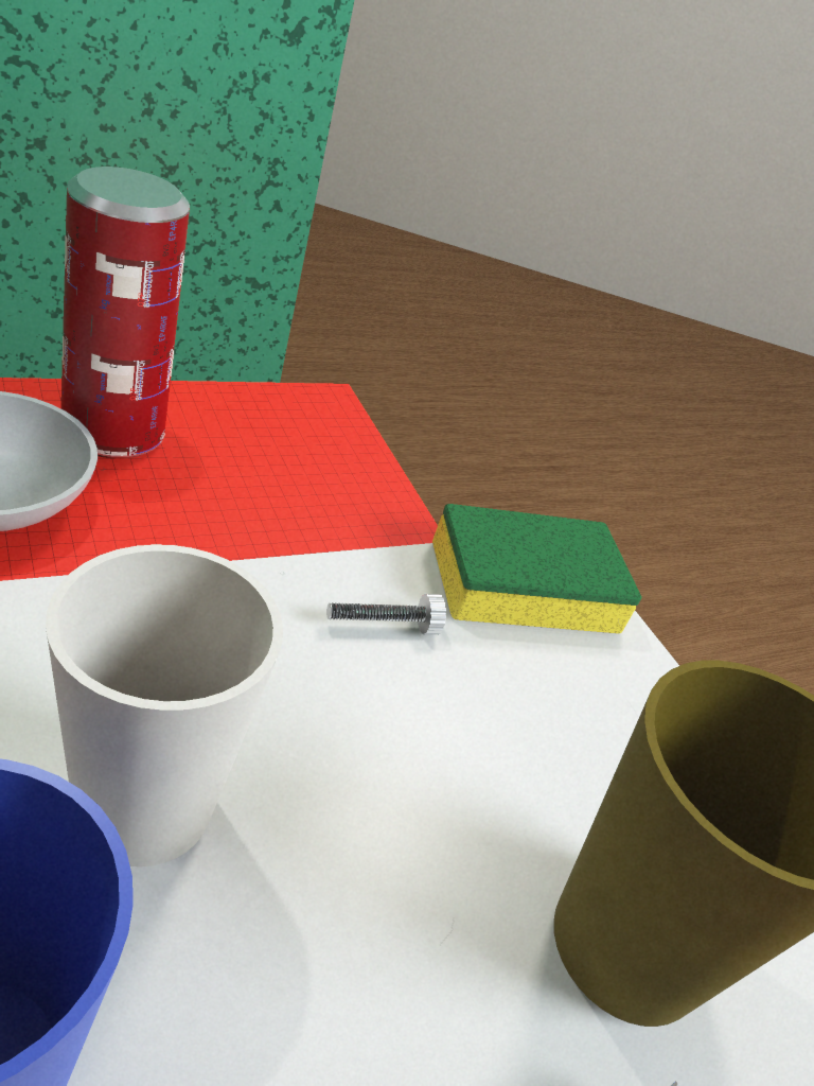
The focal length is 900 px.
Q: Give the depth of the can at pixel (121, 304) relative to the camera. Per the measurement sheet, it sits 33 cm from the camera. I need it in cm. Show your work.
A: Distance = 33.0 cm (your figure)
So the depth is 33.0 cm.
